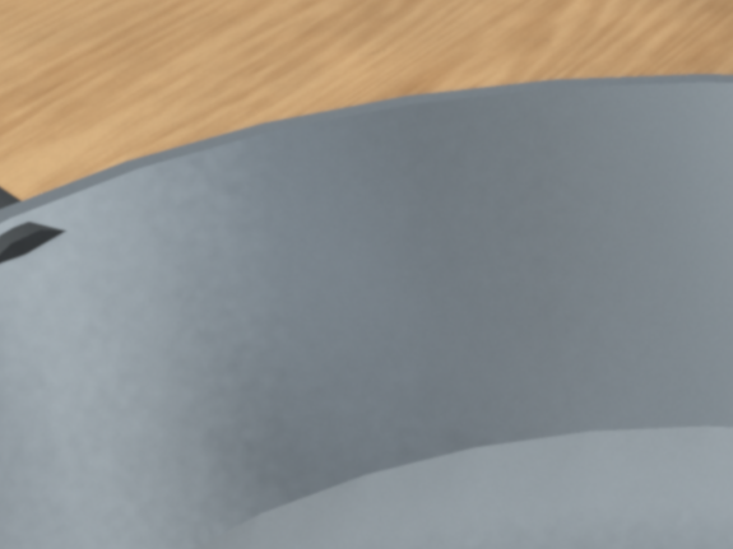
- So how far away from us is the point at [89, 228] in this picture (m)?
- 0.294 meters
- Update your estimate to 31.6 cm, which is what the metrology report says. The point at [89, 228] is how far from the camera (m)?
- 0.316 meters
